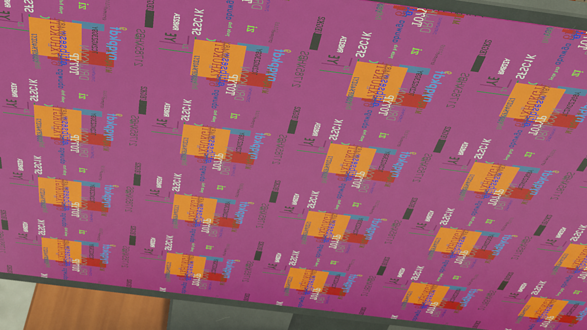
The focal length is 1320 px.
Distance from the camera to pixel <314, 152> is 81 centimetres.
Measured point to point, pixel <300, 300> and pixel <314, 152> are 22.1 centimetres apart.
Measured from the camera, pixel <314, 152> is 81 centimetres away.
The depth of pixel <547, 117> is 75.9 centimetres.
